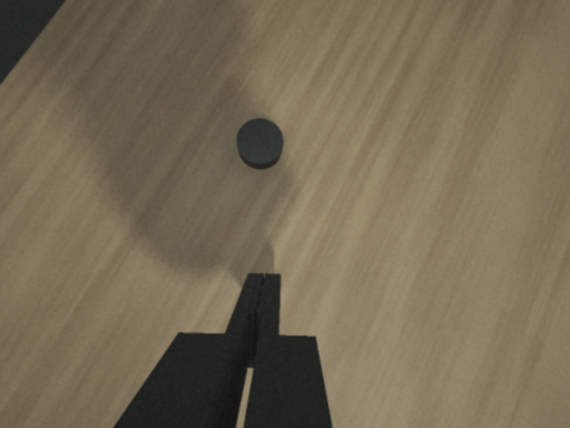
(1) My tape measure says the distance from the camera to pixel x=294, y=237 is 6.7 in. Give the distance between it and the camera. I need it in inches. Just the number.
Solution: 6.7
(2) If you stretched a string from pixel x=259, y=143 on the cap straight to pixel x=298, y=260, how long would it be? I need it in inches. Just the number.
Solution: 2.8
